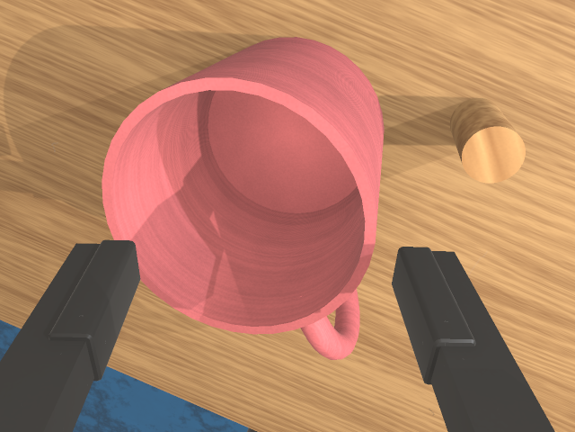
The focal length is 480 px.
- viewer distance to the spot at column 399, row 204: 212 millimetres.
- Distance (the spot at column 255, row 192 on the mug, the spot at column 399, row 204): 65 millimetres.
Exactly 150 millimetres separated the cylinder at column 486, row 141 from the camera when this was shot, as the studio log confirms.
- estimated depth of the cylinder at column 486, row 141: 150 millimetres.
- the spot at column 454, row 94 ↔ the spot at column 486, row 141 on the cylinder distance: 40 millimetres.
